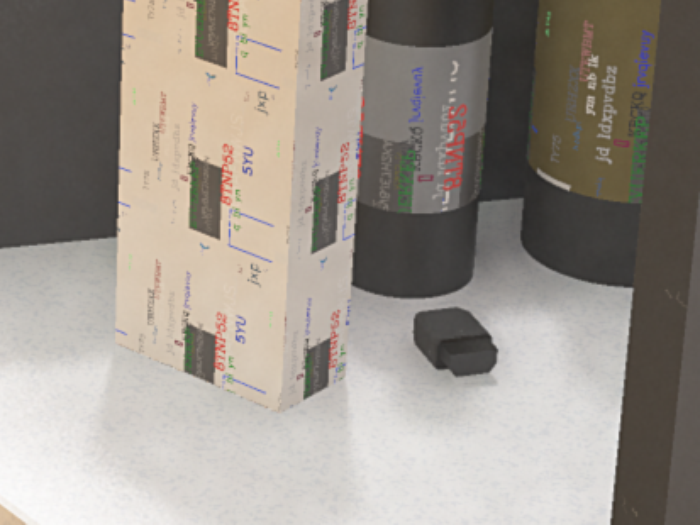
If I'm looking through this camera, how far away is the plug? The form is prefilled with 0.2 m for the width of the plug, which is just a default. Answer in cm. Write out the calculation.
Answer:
Physical size ≈ 3.0 cm
Opposite edges: (418, 346), (490, 337)
Apparent size = √((490 - 418)² + (346 - 337)²) = 73 px
Focal length ≈ 3140 px
Distance from the camera = focal length × physical size / apparent size = 3140 × 3.0 / 73 = 129.0 cm
